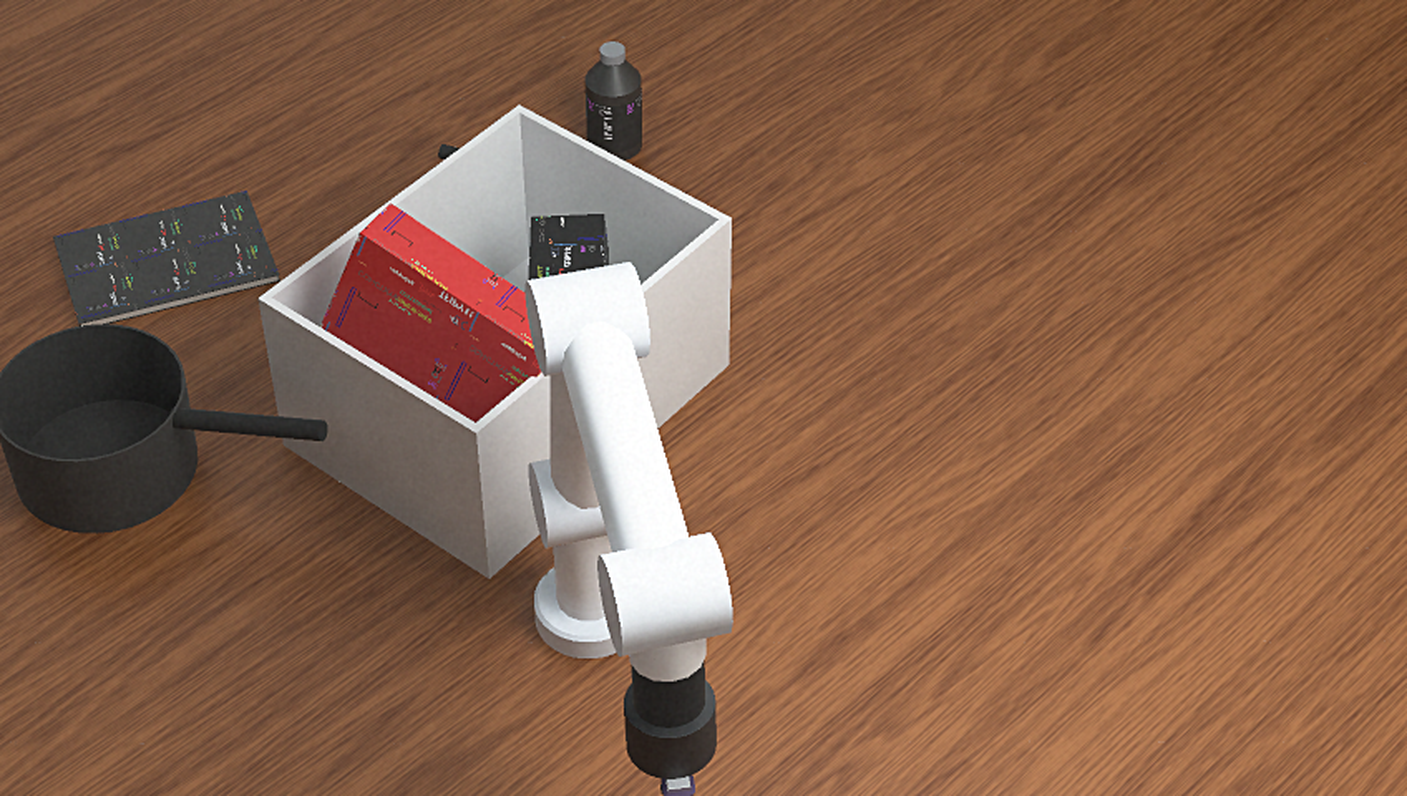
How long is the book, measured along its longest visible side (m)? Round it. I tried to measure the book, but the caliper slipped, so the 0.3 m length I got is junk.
Around 0.2 m
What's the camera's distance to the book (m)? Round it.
Around 2.8 m
